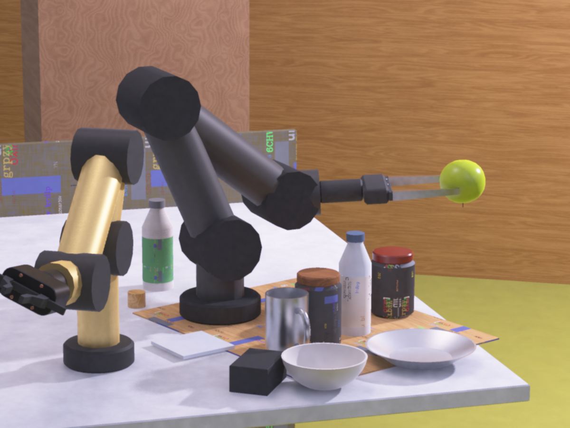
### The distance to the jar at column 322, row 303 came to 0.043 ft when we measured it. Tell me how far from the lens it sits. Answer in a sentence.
It looks closer to 9.4 ft, so I'd double-check that 0.043 ft.

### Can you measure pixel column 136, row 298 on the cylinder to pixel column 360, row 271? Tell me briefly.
Around 1.4 ft.

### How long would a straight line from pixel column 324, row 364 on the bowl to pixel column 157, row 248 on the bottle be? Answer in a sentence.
I get 1.8 ft.

